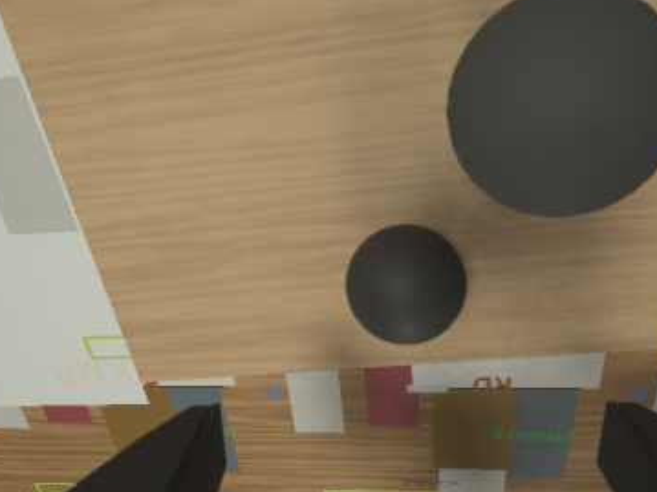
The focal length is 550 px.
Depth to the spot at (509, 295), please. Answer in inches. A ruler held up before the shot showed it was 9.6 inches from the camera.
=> 9.6 inches
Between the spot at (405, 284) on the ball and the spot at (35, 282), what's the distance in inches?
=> 7.3 inches
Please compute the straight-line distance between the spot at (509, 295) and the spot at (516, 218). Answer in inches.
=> 1.5 inches
